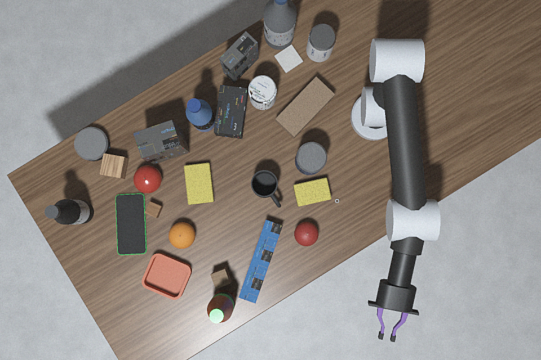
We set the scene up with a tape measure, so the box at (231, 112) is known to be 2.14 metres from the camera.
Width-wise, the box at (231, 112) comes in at 0.1 metres.
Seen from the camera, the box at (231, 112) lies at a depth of 2.14 metres.
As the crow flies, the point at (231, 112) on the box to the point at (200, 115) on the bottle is 0.17 metres.
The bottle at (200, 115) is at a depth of 2 metres.
